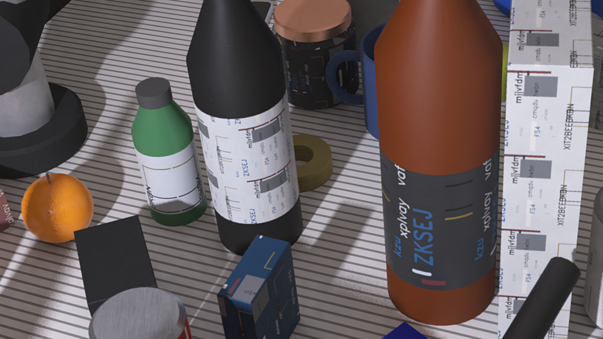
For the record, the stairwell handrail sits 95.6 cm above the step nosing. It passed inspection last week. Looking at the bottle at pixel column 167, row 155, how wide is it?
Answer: roughly 5.2 cm
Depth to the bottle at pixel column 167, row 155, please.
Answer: 90.2 cm or so.
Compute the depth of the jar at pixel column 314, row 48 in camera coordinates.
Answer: Somewhere near 102.2 cm.
